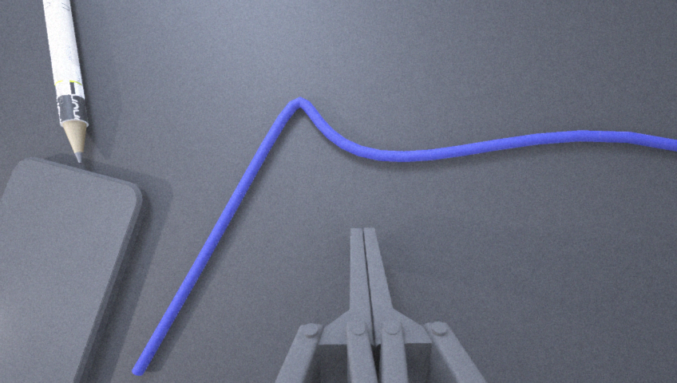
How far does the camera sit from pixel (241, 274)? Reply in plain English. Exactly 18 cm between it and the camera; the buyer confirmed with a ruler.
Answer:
That's 18 cm.
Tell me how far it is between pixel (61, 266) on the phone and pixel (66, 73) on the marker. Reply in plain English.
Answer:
Straight line: 10.7 cm.
